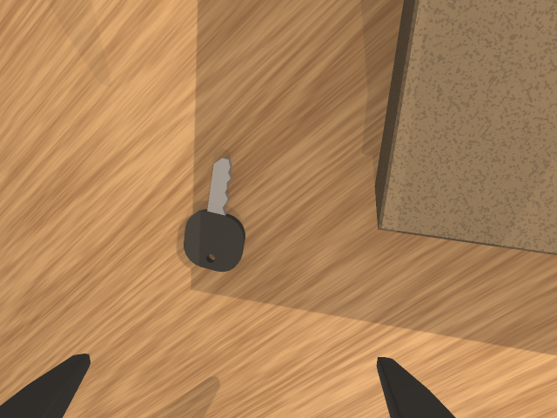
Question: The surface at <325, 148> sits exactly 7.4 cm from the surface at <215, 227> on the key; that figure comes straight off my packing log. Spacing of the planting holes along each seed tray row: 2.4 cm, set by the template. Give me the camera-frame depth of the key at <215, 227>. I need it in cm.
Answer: 23.2 centimeters

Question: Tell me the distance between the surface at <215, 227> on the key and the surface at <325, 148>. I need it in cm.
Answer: 7.4 centimeters

